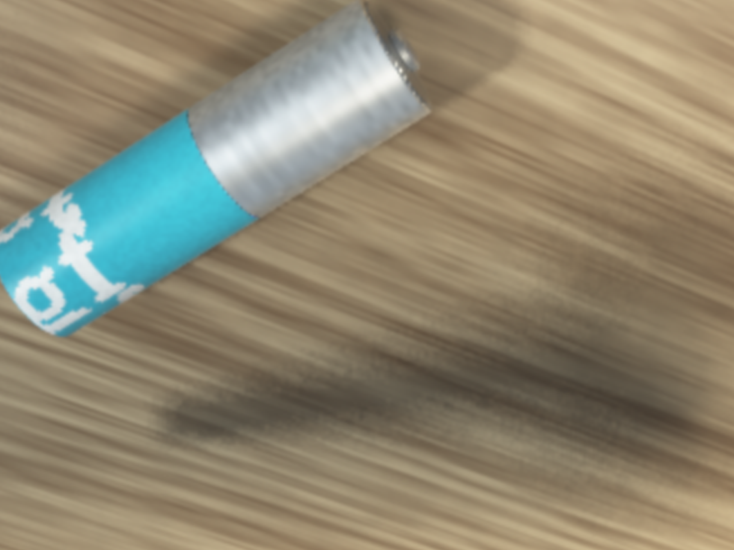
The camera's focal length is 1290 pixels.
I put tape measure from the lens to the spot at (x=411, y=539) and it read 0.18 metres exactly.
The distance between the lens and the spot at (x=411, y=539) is 0.18 metres.
